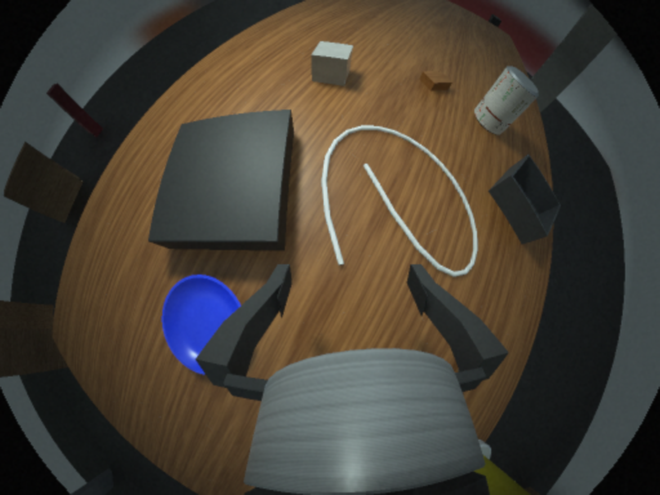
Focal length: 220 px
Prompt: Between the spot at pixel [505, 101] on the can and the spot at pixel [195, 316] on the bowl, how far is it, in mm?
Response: 512mm

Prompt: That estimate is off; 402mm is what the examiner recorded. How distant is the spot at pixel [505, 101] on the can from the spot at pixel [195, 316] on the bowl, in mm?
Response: 402mm

